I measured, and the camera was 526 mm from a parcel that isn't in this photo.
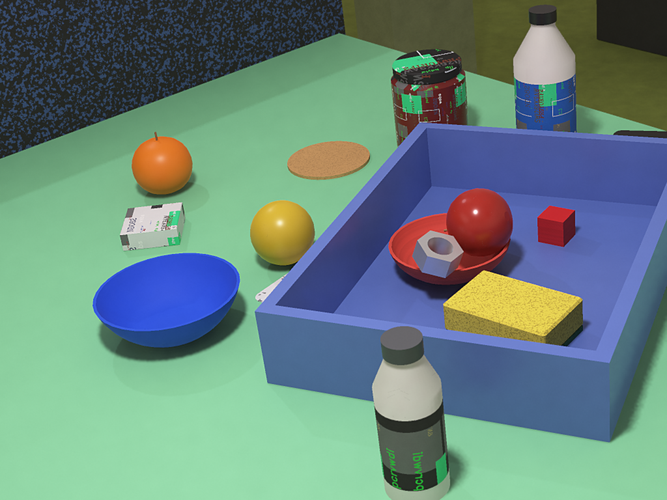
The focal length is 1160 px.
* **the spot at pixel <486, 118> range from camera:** 1469 mm
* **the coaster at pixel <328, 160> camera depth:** 1405 mm
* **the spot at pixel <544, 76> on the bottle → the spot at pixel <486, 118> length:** 220 mm
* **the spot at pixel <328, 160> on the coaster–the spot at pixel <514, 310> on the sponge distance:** 461 mm
